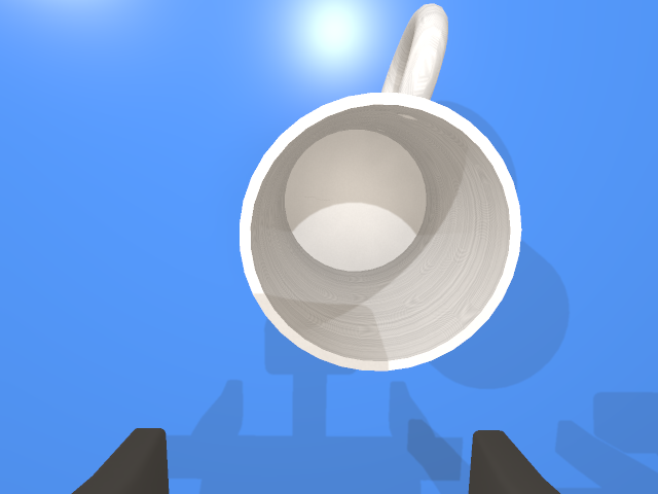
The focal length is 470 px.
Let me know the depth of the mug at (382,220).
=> 23.4 centimetres
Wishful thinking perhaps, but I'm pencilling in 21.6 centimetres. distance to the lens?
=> 23.4 centimetres
